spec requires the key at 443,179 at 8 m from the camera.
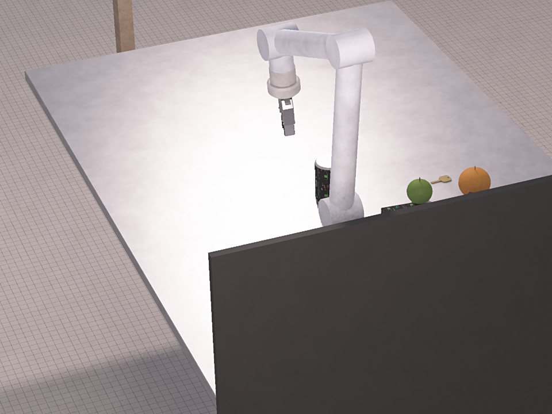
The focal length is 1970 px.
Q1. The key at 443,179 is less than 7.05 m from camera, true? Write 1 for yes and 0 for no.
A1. 1

